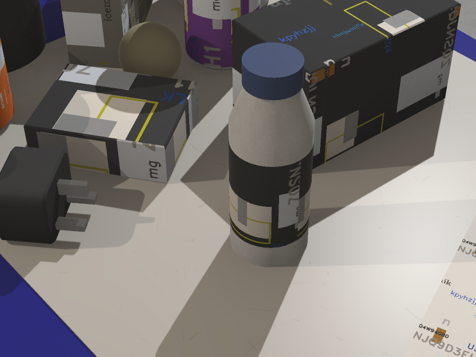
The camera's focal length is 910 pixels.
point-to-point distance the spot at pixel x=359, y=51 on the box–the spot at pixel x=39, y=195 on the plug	19.6cm.
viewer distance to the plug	47.7cm.
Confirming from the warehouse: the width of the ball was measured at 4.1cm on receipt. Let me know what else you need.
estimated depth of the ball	58.3cm.
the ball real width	4.1cm.
